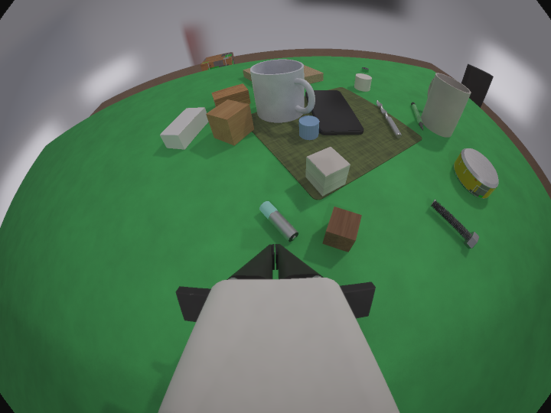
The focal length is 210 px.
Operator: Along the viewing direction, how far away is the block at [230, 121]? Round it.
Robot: Maybe 27 cm.
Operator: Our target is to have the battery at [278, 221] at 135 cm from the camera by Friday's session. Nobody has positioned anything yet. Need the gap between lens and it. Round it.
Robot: I'd estimate 21 cm.
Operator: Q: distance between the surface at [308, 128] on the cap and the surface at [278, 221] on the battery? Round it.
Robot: approx 15 cm
